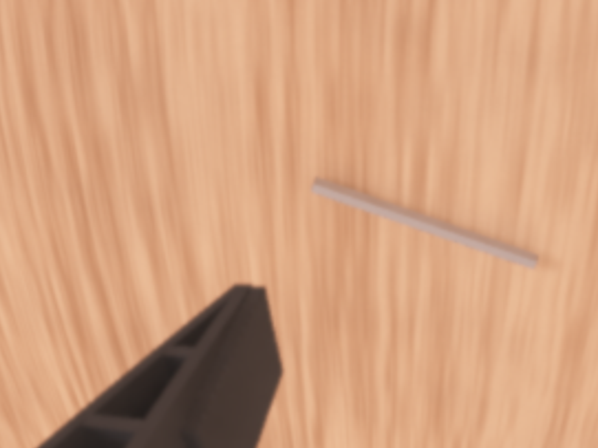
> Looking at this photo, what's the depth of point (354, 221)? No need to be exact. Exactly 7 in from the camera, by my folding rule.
7 in.
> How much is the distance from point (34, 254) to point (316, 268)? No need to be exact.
4 in.
